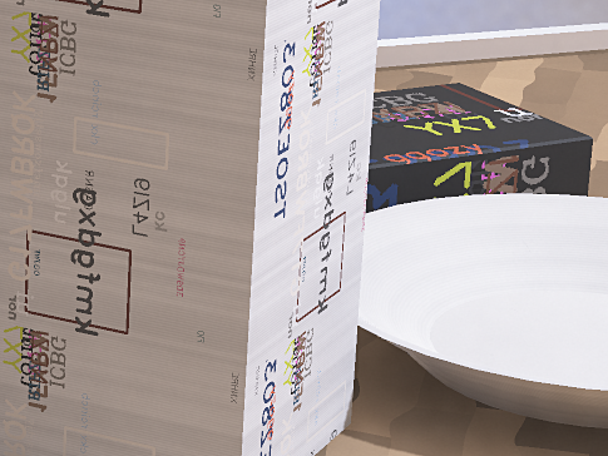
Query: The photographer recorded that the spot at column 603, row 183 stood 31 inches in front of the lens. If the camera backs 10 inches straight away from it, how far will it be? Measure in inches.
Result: That comes to 41 inches.
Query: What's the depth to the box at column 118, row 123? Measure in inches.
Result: 20 inches.
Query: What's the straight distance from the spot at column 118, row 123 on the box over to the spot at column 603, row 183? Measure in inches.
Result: I get 12 inches.
